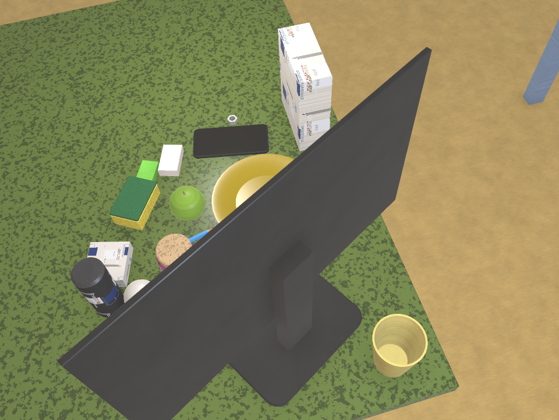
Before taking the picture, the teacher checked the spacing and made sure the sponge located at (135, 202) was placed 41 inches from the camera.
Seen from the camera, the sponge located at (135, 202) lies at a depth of 41 inches.
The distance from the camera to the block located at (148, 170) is 43.6 inches.
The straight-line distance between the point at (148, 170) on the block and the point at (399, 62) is 62 inches.
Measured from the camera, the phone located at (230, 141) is 45.3 inches away.
